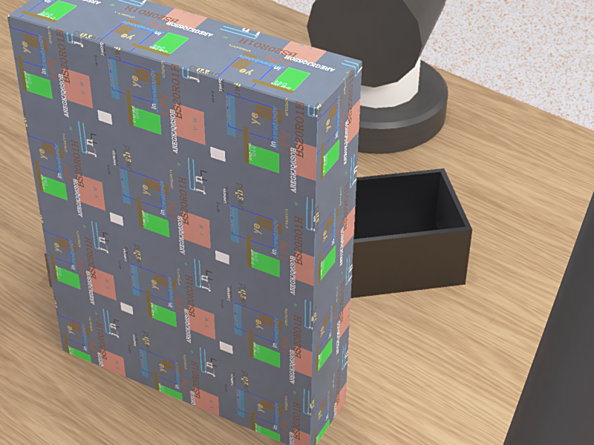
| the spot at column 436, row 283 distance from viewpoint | 97 centimeters |
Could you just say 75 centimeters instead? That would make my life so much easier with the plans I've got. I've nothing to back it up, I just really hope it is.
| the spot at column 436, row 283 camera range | 97 centimeters |
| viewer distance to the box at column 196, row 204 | 74 centimeters |
